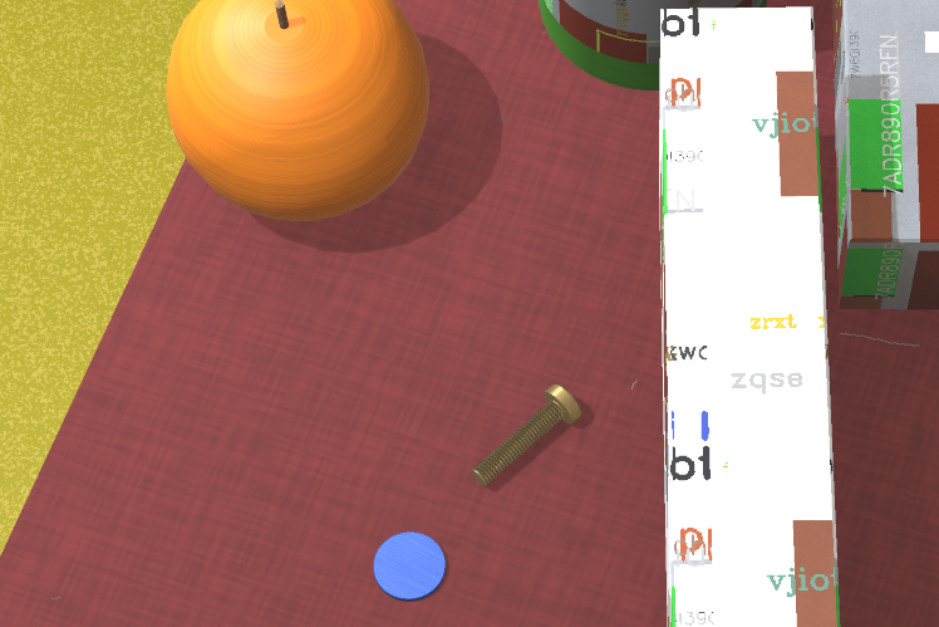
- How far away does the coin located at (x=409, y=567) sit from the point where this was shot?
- approx. 74.2cm
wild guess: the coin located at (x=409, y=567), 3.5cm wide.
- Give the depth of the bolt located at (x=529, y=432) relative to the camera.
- approx. 75cm
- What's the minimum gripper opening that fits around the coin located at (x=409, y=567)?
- approx. 1.9cm
